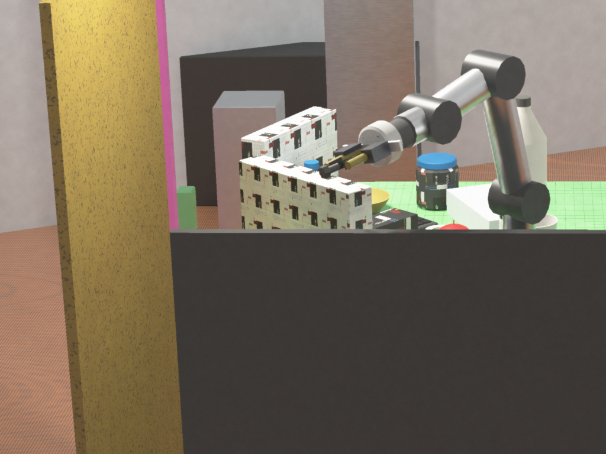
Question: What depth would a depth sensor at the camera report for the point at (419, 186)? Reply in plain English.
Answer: The distance between the lens and the point at (419, 186) is 3.83 metres.

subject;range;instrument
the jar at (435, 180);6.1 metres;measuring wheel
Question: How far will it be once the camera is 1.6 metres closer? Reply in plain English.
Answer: It works out to 4.5 metres.

